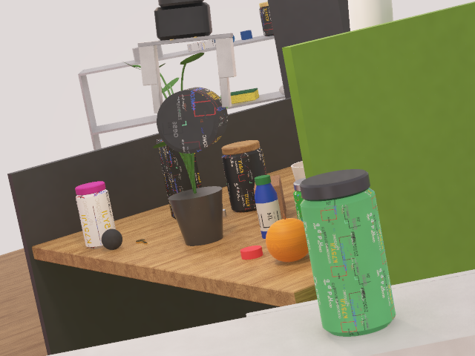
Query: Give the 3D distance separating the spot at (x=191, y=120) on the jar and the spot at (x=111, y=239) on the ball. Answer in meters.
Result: 0.83 meters.
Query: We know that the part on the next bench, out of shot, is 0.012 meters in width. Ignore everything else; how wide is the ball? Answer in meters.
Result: 0.04 meters.
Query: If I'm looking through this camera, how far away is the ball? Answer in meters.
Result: 2.49 meters.
